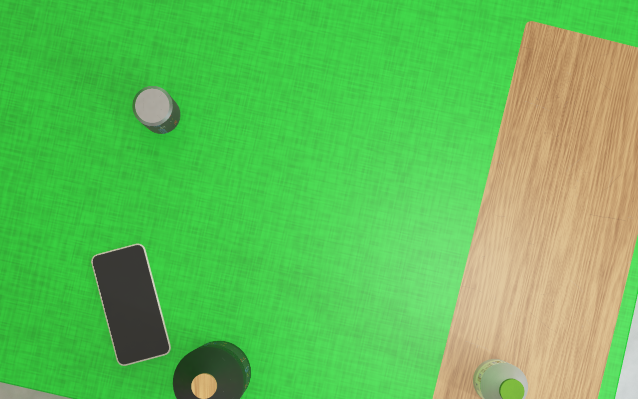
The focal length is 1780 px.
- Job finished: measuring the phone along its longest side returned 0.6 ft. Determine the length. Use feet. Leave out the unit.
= 0.6
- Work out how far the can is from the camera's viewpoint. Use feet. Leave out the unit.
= 8.9
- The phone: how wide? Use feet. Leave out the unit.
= 0.3
